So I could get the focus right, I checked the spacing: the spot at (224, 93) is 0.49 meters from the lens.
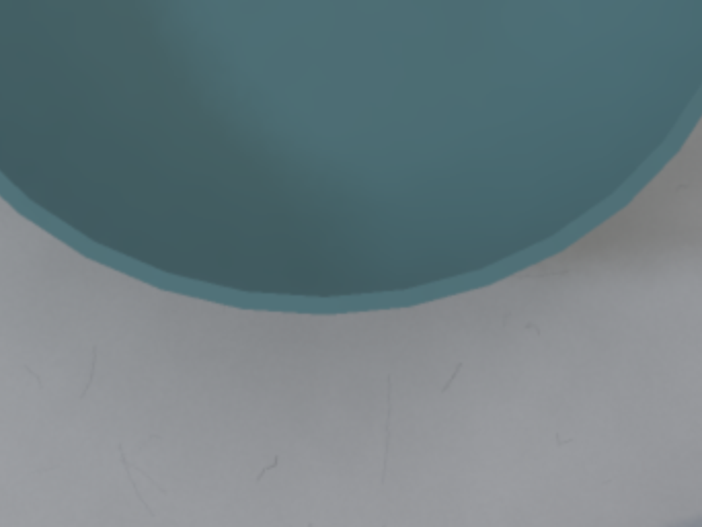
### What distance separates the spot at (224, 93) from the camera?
0.49 meters

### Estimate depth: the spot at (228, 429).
0.468 meters

